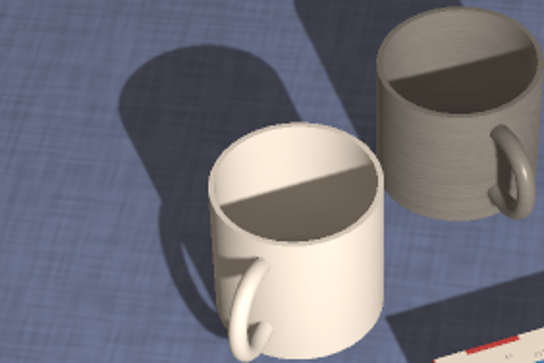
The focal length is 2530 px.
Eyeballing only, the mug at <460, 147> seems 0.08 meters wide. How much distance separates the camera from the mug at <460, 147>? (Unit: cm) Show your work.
Physical span: about 8.6 cm
Opposite edges: (377, 113), (539, 113)
Span in the image = 539 - 377 = 162 px
Distance from the camera = focal length * physical span / span in the image = 2530 * 8.6 / 162 = 134.3 cm
